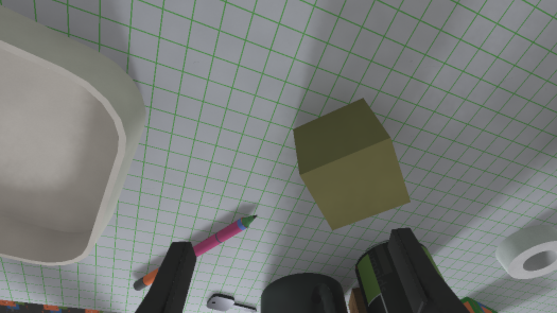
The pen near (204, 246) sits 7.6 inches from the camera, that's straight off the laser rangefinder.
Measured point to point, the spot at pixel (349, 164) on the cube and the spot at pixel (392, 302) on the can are 4.3 inches apart.
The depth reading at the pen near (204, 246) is 7.6 inches.
